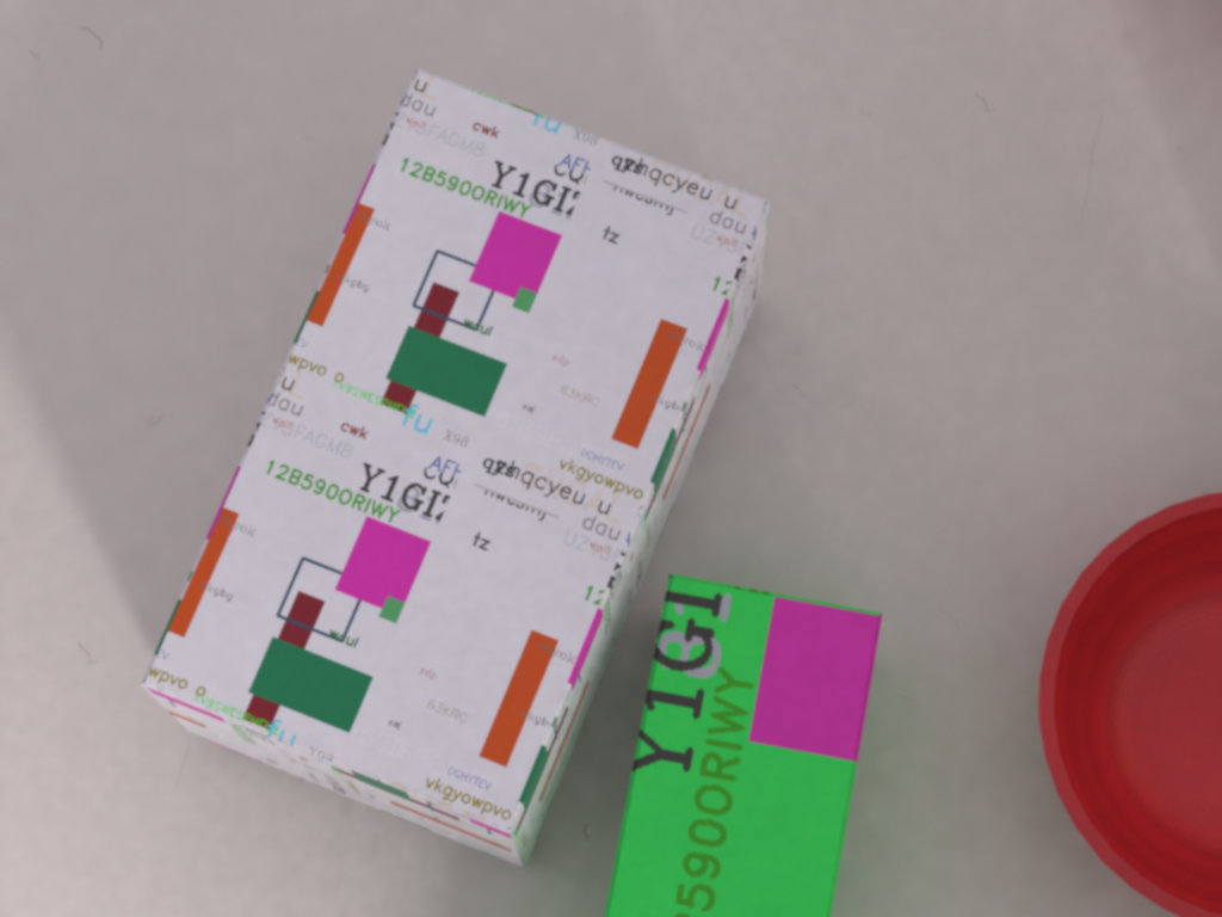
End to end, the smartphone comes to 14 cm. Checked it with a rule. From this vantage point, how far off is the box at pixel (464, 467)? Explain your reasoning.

True span ≈ 13.8 cm
Endpoints: (327, 789), (594, 134)
Span in pixels = √((594 - 327)² + (789 - 134)²) = 707 px
Focal length ≈ 2880 px
Distance from the camera = focal length · true span / span in pixels = 2880 · 13.8 / 707 = 56.2 cm
